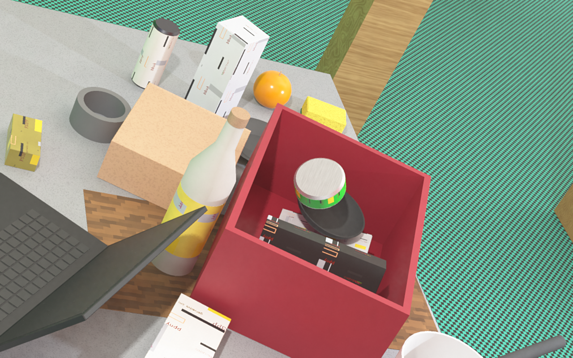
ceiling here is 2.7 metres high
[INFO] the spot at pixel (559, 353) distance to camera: 3.2 metres
